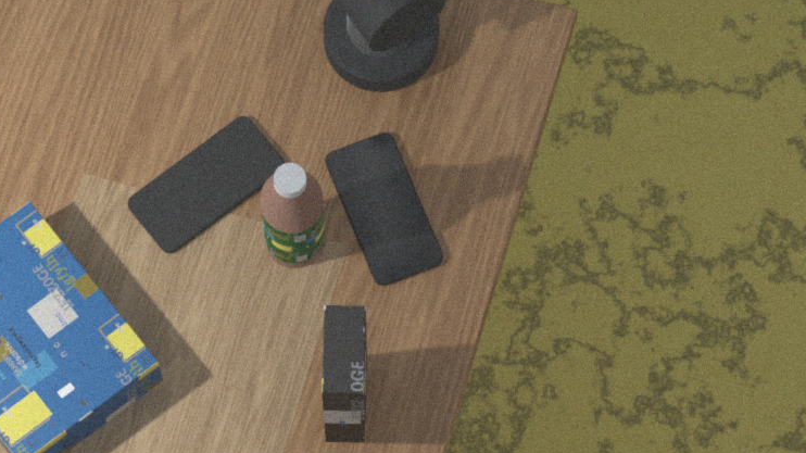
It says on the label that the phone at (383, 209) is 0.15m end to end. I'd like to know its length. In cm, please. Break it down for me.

Physical span ≈ 15.0 cm (as stated)
No estimate is needed, so the answer is 15.0 cm.
